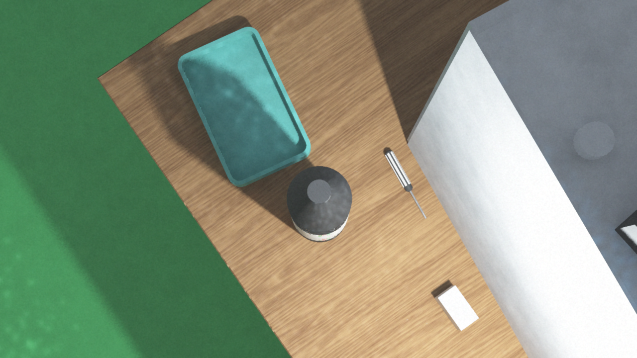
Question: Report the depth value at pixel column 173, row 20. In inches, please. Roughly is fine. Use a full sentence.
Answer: Relative to the camera, pixel column 173, row 20 sits at a depth of 93 inches.

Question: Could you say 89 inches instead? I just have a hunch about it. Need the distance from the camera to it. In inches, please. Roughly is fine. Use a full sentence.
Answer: Measured from the camera, pixel column 173, row 20 is 93 inches away.

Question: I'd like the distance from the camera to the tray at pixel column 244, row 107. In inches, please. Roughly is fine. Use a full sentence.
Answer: The tray at pixel column 244, row 107 has a depth from the camera of 57 inches.

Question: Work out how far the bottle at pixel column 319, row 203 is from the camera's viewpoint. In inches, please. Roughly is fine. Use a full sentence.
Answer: The distance between the lens and the bottle at pixel column 319, row 203 is 44 inches.

